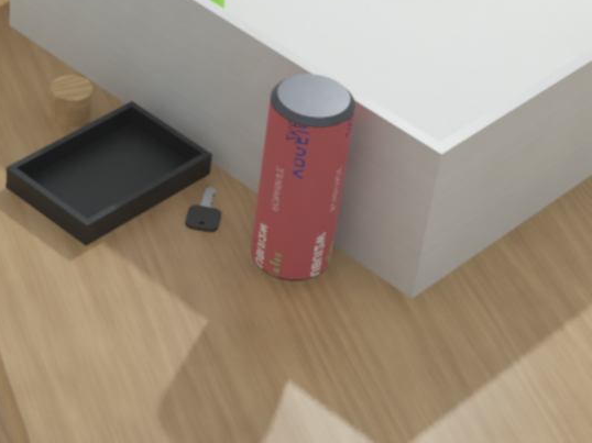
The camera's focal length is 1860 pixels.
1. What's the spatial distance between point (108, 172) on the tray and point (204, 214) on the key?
It comes to 77 millimeters.
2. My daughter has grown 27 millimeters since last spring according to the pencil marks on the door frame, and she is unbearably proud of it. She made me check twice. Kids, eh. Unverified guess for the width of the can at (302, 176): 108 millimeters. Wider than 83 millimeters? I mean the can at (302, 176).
Nope
